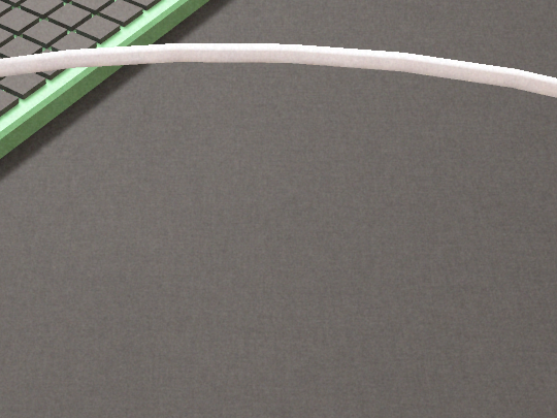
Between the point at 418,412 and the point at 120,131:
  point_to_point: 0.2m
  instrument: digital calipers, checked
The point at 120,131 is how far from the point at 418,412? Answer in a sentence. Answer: It comes to 0.2m.
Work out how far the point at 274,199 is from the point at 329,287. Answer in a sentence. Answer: I get 0.056m.
